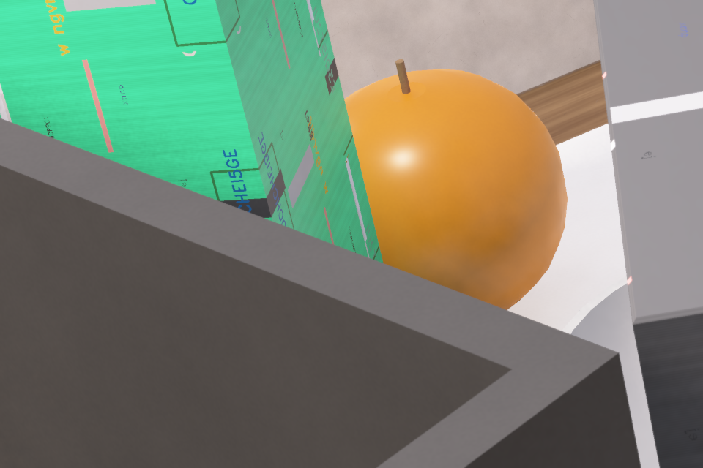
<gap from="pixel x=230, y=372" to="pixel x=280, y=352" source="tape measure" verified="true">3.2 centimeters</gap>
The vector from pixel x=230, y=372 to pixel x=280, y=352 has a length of 3.2 centimeters.
